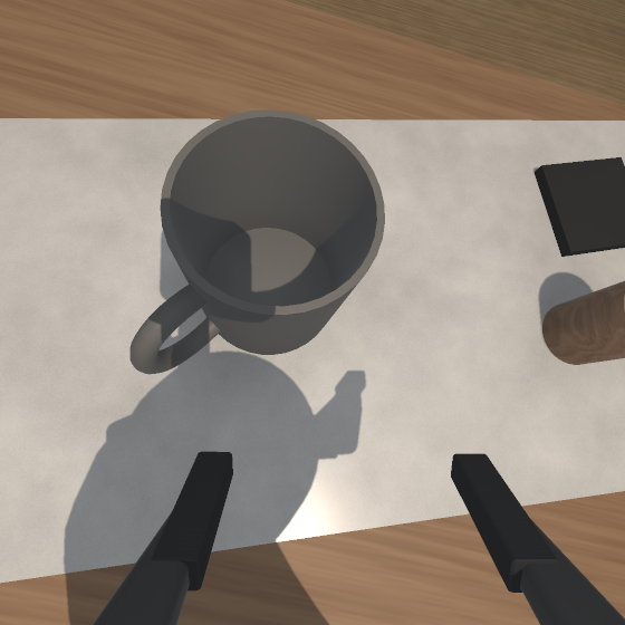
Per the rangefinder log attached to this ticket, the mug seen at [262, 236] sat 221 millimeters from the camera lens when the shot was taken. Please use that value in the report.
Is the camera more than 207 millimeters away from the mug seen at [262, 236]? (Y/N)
Y
